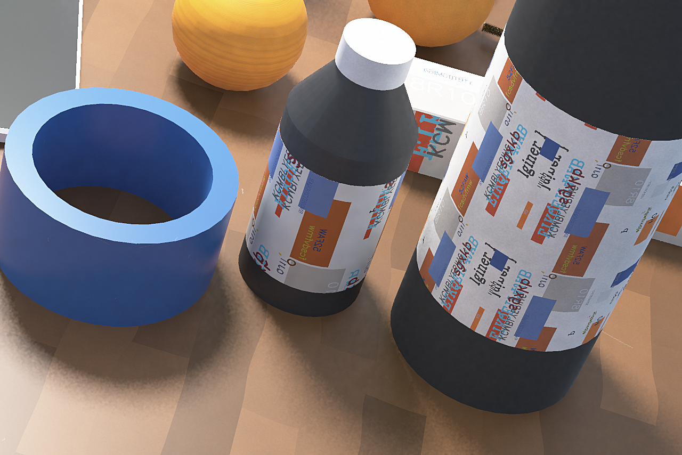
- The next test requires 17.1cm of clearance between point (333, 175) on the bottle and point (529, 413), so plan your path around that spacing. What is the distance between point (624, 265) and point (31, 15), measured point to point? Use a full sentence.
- The 3D distance between point (624, 265) and point (31, 15) comes to 32.8cm.
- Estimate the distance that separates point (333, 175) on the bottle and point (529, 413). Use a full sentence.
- A straight line from point (333, 175) on the bottle to point (529, 413) would be 13.9cm long.
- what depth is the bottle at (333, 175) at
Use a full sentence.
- The depth at the bottle at (333, 175) is 65.2cm.
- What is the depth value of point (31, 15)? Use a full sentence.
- Point (31, 15) sits 79.8cm from the camera.
